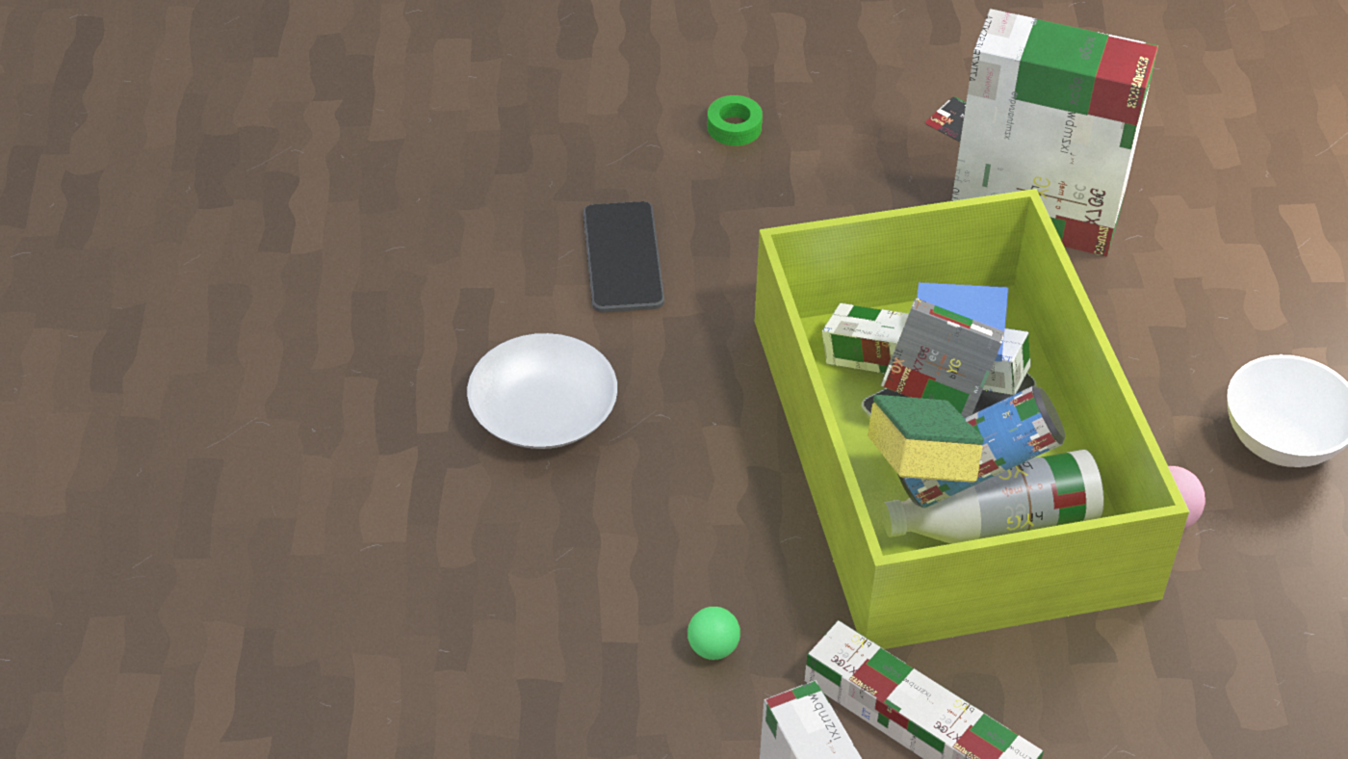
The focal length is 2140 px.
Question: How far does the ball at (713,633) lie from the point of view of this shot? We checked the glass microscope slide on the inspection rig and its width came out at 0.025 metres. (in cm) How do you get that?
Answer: Real size ≈ 4.2 cm
Edges: (687, 633), (739, 633)
Size in pixels = 739 - 687 = 52 px
Distance from the camera = focal length × real size / size in pixels = 2140 × 4.2 / 52 = 172.8 cm
